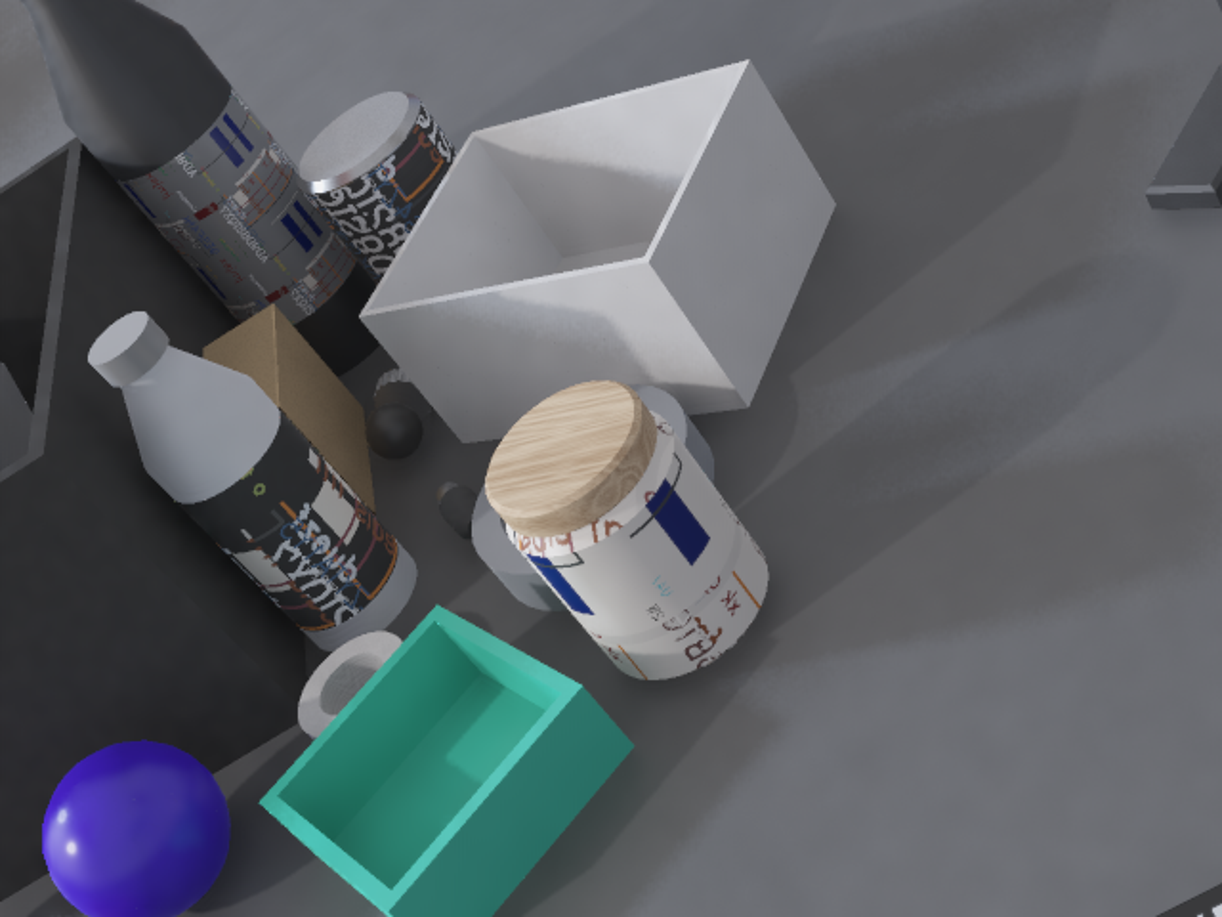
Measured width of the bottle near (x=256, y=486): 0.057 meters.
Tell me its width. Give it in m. 0.057
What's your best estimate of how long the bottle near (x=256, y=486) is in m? 0.175
